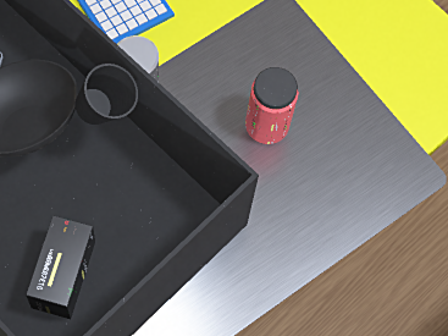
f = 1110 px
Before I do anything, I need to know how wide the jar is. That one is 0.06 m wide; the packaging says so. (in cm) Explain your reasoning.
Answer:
Actual span = 6.0 cm (your figure)
There's nothing to calculate: the width is 6.0 cm.
